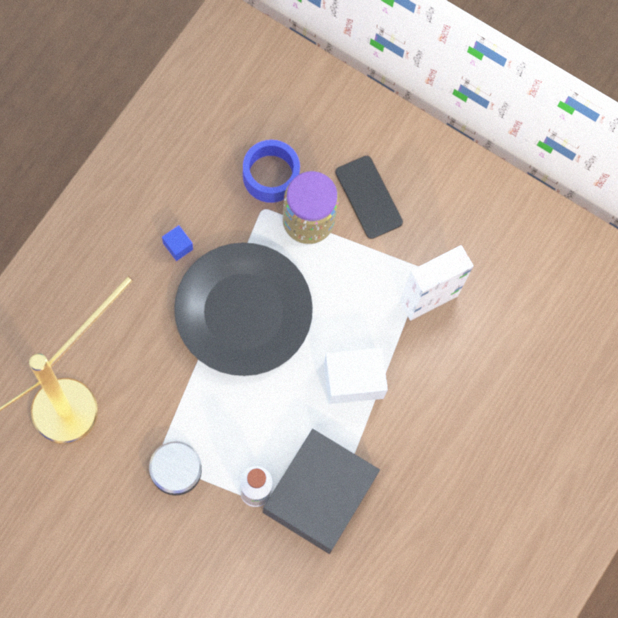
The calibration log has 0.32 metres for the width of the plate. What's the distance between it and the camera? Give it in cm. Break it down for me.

Actual size ≈ 32.0 cm (your figure)
Endpoints: (195, 357), (291, 262)
Size in pixels = √((291 − 195)² + (357 − 262)²) = 135 px
Focal length ≈ 1510 px
Depth = focal length × actual size / size in pixels = 1510 × 32.0 / 135 = 357.9 cm
